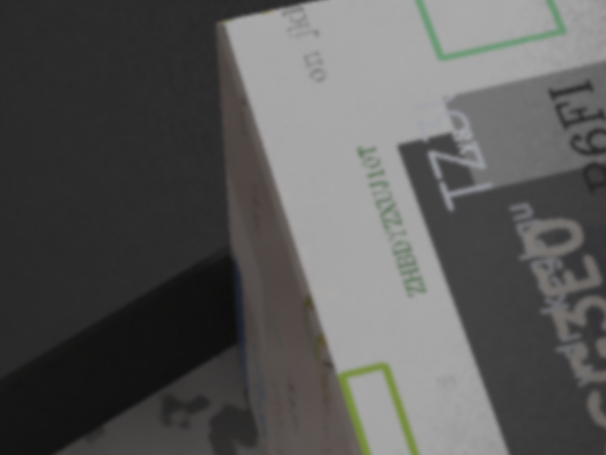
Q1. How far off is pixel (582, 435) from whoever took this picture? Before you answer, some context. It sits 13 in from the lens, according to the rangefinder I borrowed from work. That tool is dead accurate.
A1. 13 in from the camera.

